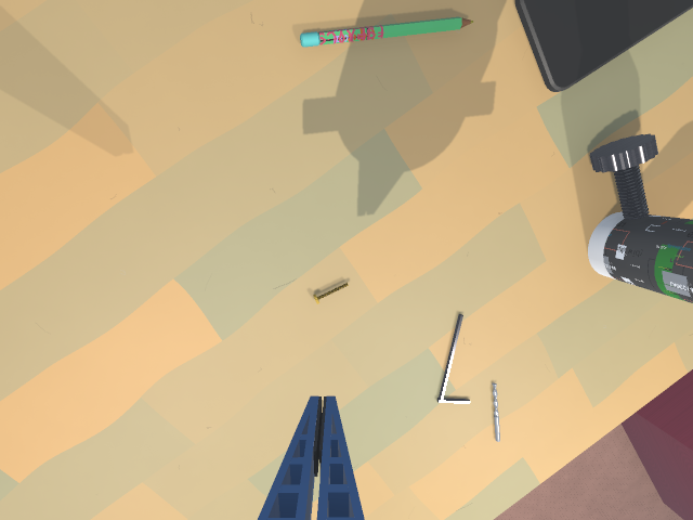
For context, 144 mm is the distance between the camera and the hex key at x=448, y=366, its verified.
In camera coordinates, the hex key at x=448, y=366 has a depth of 144 mm.
